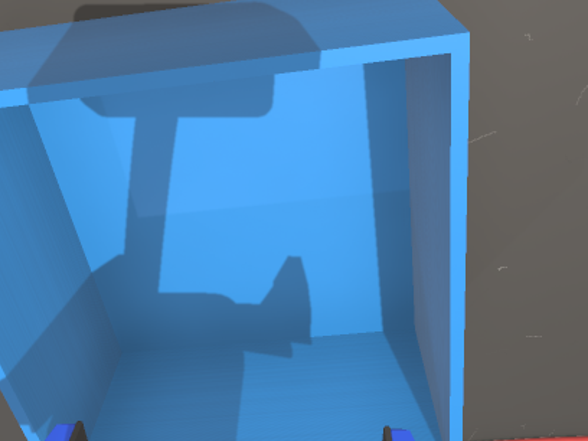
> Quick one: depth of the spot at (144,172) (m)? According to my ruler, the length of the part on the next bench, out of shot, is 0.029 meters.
0.238 meters
